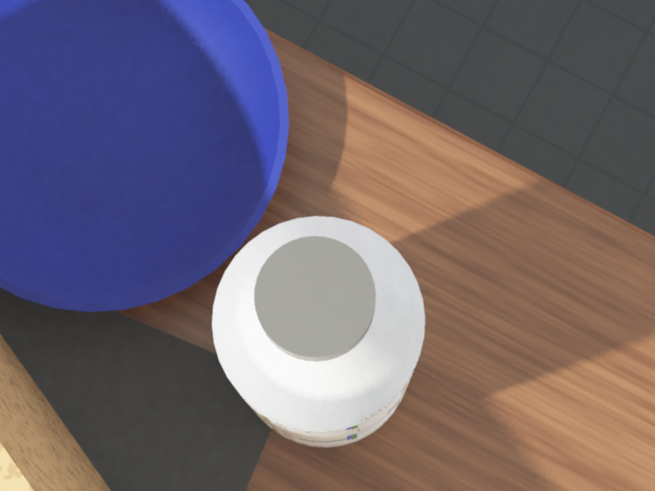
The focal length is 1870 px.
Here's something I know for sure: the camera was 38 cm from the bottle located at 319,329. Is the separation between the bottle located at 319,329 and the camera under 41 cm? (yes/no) yes
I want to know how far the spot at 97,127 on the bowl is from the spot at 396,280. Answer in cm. 16 cm
